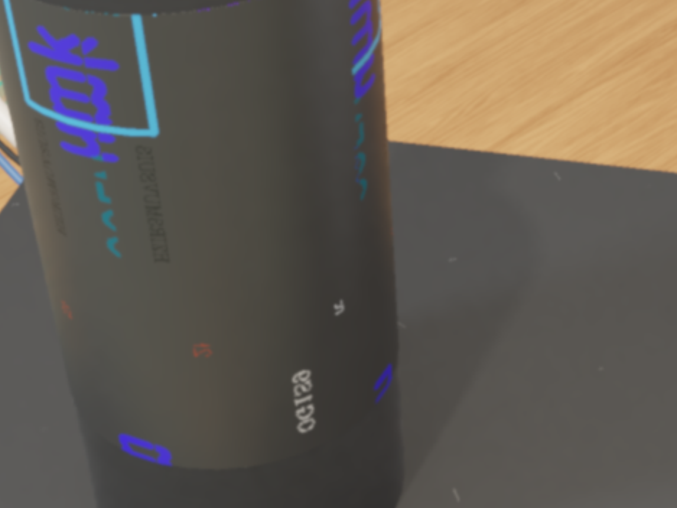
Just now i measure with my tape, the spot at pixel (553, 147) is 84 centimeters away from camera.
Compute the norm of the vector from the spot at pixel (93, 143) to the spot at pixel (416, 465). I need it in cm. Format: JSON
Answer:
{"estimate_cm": 11}
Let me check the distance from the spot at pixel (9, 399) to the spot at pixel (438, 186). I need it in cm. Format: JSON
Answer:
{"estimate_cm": 11}
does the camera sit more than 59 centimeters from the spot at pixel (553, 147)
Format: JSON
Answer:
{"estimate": true}
